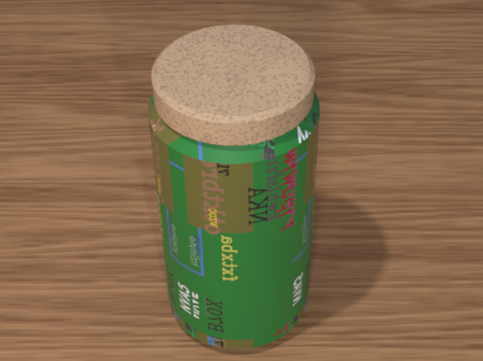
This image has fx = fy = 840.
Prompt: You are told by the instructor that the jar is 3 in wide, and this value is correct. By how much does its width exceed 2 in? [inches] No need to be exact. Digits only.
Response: 1

